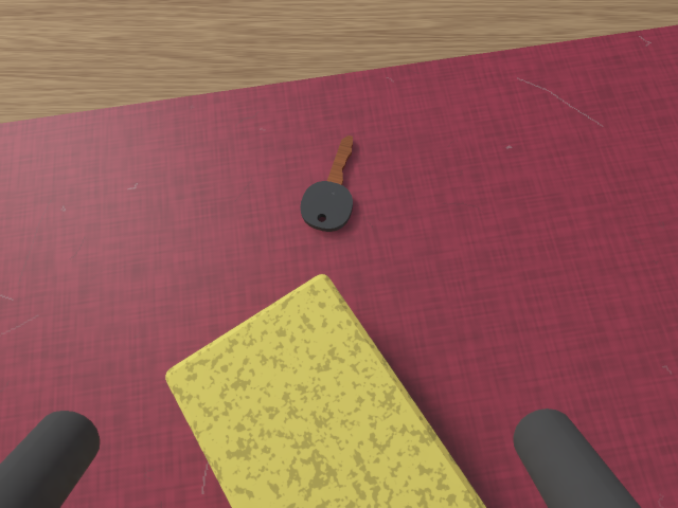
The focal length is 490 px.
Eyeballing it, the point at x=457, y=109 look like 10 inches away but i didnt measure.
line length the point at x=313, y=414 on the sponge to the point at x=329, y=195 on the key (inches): 4
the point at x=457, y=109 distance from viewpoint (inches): 9
